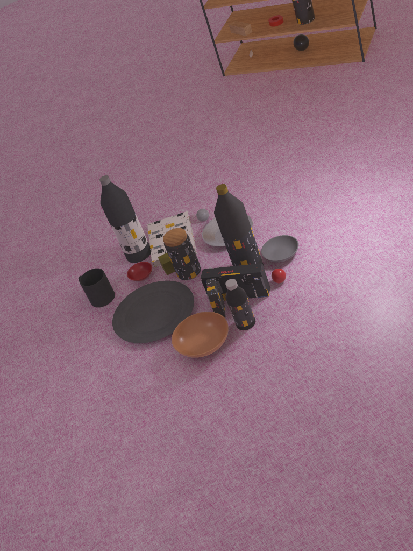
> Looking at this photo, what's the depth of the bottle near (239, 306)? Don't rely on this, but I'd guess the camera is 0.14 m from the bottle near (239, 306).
2.09 m
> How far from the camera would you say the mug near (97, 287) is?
2.36 m
